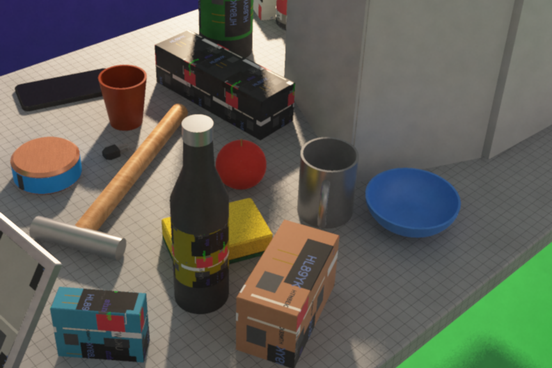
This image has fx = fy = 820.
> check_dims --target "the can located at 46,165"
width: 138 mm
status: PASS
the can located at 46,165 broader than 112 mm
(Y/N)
Y
